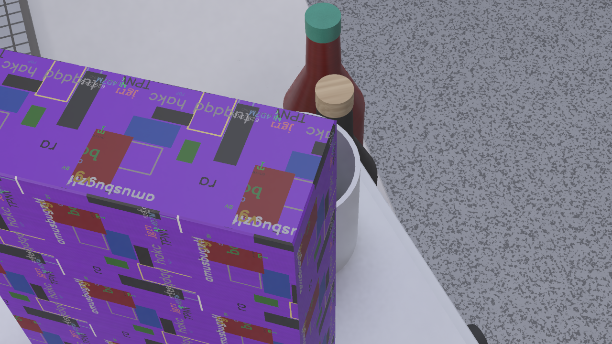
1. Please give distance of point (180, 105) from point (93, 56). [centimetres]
80.3 cm
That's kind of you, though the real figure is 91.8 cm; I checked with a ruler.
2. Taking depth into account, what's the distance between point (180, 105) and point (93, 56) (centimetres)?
91.8 cm
